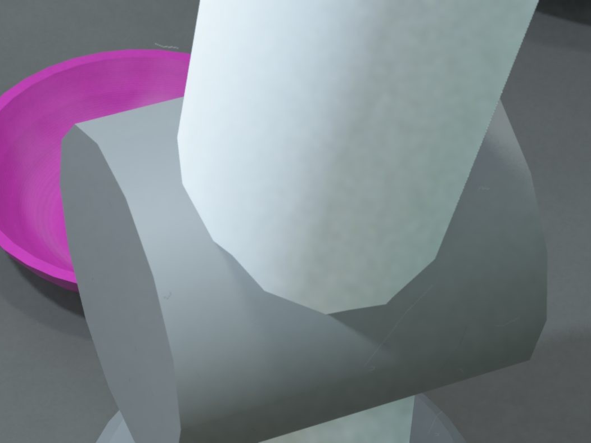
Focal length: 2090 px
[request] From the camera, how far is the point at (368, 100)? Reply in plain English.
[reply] 11.6 in, roughly.
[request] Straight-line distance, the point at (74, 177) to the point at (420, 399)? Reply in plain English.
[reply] Around 4.2 in.
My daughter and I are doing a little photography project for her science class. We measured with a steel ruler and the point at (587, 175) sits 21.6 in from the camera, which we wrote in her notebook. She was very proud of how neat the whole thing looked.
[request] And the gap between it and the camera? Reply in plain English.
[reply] The camera is 21.6 in from the point at (587, 175).
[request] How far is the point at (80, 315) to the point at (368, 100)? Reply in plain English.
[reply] I get 8.8 in.
